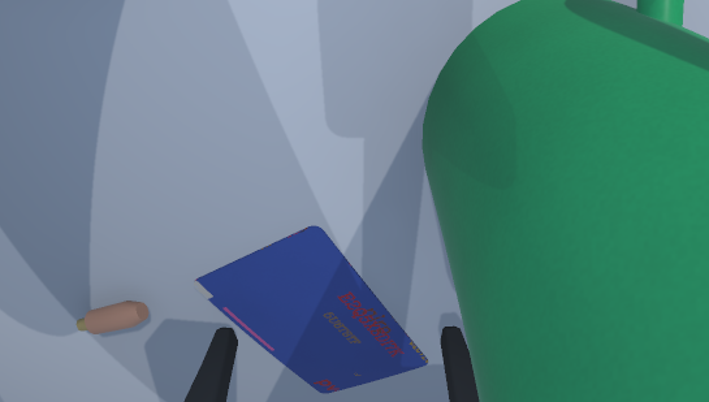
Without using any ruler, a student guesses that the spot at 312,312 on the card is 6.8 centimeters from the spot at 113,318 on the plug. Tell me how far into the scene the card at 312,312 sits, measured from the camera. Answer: 14.2 centimeters
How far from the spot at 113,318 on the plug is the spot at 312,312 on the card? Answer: 7.8 centimeters
